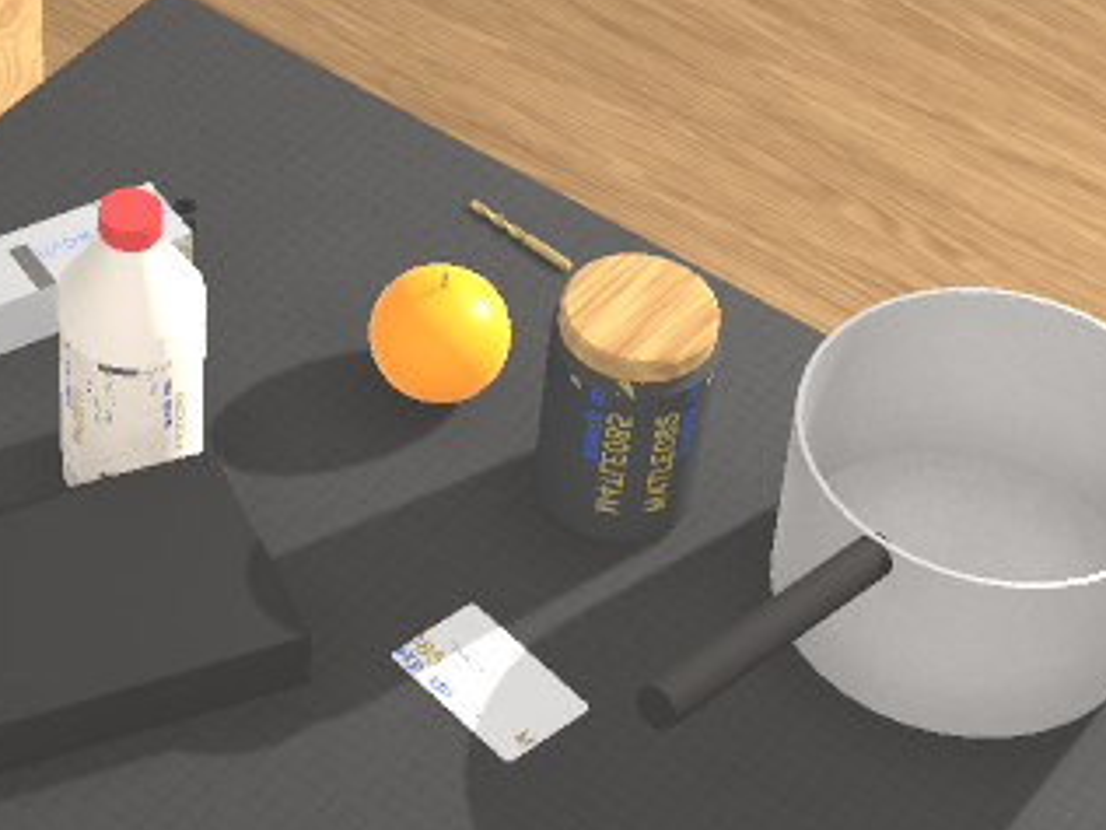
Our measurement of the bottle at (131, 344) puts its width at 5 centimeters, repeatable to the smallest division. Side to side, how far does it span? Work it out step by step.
Physical span = 5.0 cm (given)
There's nothing to calculate: the width is 5.0 cm.
